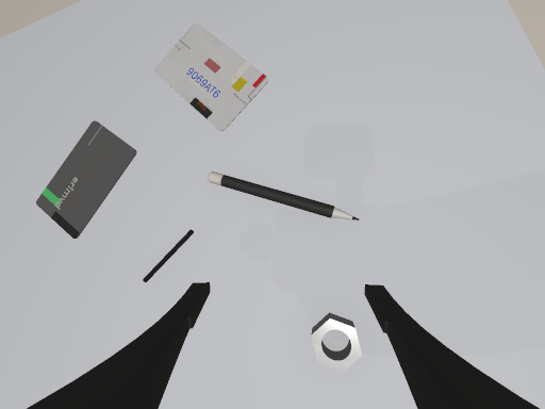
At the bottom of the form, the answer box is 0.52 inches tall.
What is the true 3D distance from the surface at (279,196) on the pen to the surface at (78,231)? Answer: 6.5 inches
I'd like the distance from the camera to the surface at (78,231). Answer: 8.2 inches
